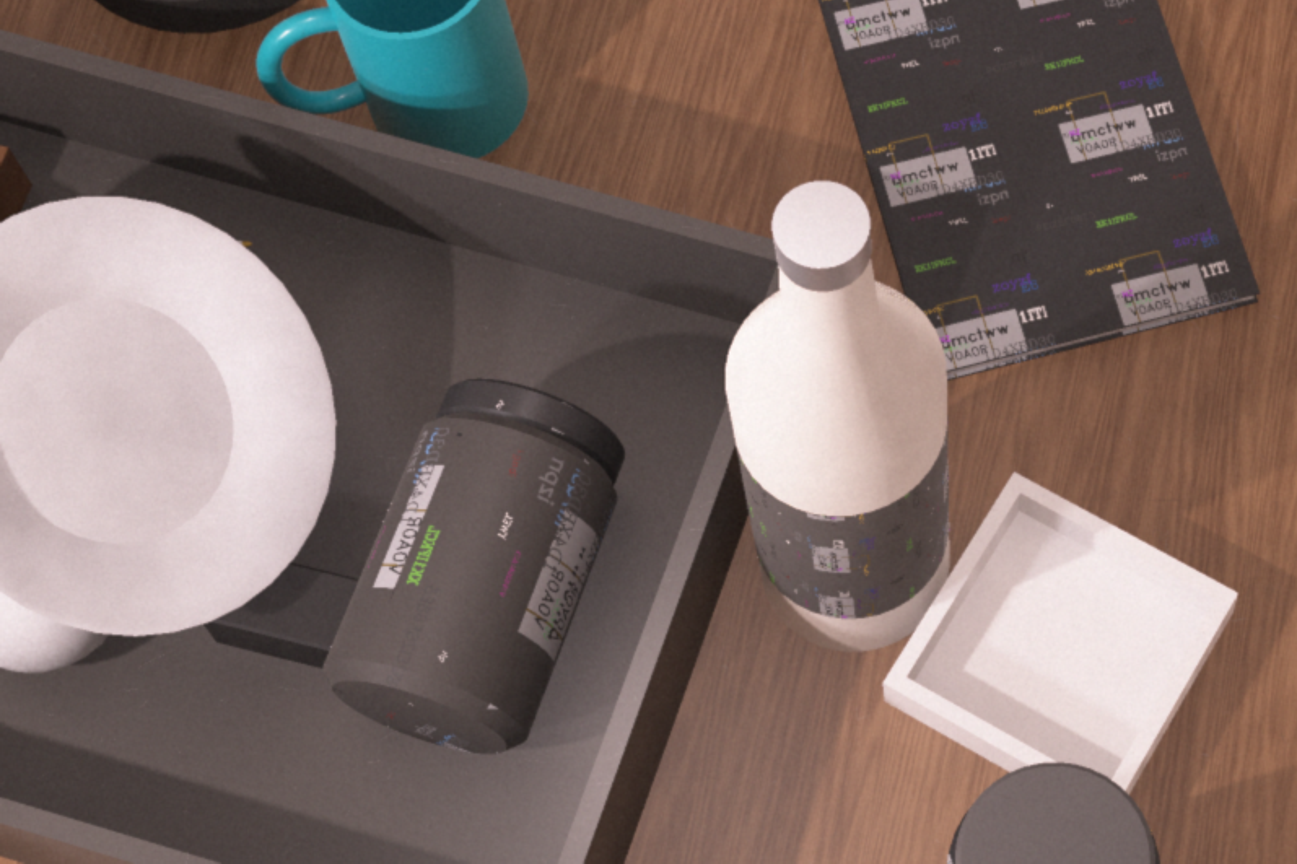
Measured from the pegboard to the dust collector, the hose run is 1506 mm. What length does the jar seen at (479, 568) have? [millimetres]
140 mm
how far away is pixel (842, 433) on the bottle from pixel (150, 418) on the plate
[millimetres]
300 mm
